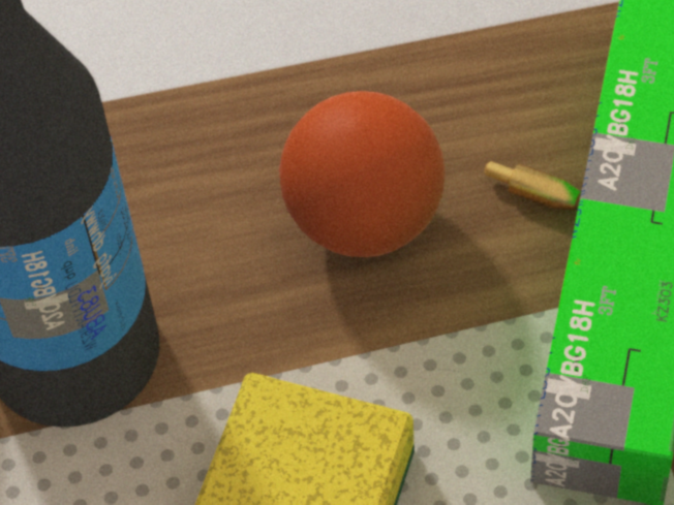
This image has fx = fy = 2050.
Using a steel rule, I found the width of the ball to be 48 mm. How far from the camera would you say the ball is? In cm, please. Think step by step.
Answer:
Physical span = 4.8 cm (your figure)
Opposite edges: (298, 123), (426, 226)
Span in pixels = sqrt((426 - 298)^2 + (226 - 123)^2) = 164 px
Depth = focal length * physical span / span in pixels = 2050 * 4.8 / 164 = 60.0 cm
